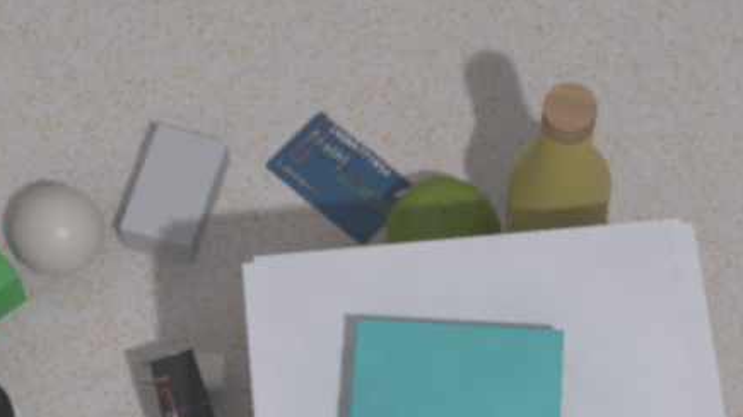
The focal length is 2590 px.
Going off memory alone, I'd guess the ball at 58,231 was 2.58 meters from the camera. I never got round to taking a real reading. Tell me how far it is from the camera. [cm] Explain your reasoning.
True size ≈ 5.5 cm
Endpoints: (12, 231), (103, 231)
Size in the image = 103 − 12 = 91 px
Depth = focal length × true size ÷ size in the image = 2590 × 5.5 ÷ 91 = 156.5 cm
